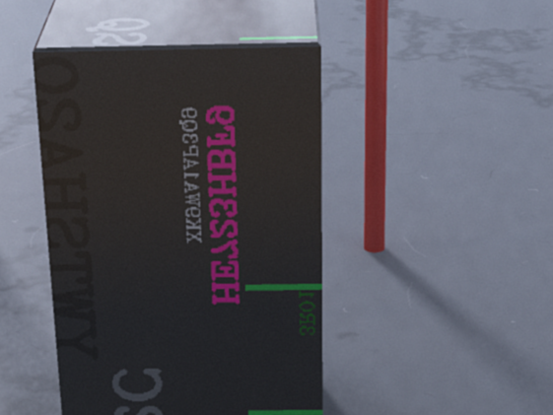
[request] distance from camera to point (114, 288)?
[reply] 15 inches
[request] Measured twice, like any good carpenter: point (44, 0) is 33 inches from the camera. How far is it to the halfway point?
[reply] 16.5 inches
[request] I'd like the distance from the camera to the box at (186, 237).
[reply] 14.9 inches
